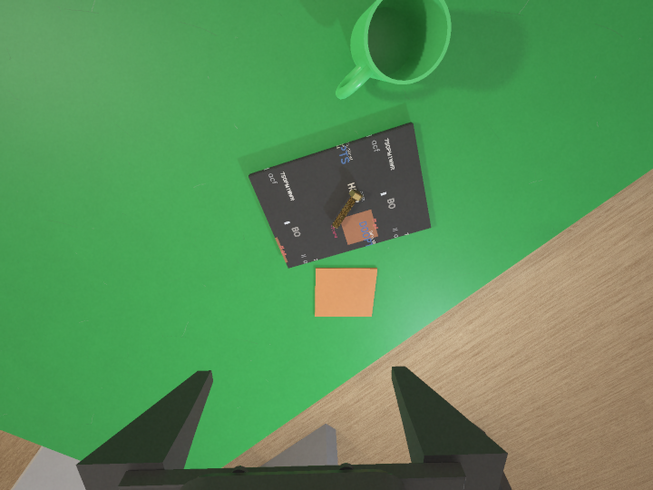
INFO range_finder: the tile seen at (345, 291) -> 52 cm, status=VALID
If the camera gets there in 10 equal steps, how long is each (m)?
0.052 m.
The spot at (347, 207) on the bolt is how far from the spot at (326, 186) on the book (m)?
Approximately 0.038 m.
